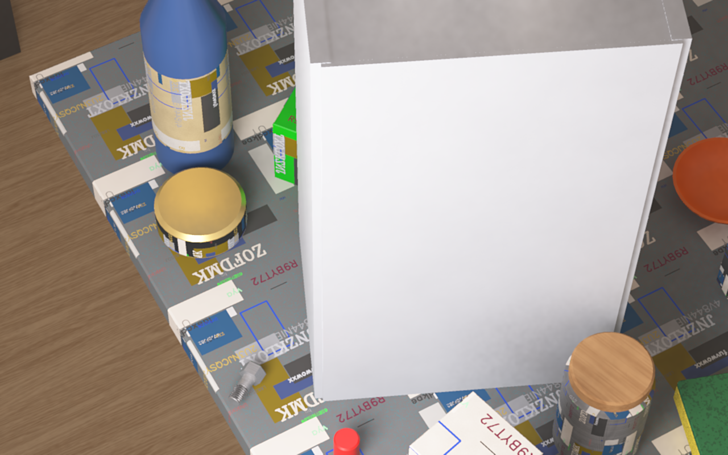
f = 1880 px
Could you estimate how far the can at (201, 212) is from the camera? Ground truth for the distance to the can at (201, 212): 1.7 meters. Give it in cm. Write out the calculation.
Depth: about 170.0 cm (given)
So the depth is 170.0 cm.
